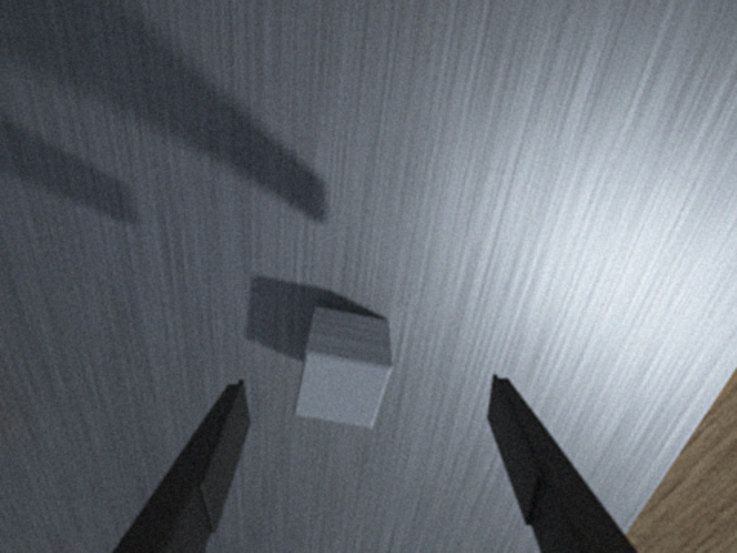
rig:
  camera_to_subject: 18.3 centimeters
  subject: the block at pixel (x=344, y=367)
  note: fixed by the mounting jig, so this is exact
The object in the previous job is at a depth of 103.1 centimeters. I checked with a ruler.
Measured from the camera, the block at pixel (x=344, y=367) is 18.3 centimeters away.
